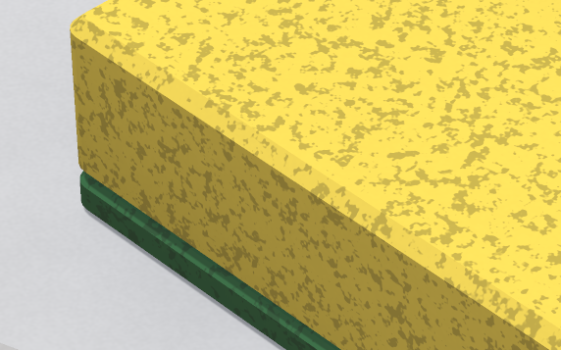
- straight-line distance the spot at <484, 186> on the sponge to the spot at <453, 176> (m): 0.004
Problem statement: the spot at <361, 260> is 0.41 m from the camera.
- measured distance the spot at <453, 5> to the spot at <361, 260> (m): 0.047
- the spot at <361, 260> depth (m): 0.41
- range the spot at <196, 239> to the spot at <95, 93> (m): 0.024
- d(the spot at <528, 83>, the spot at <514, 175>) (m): 0.019
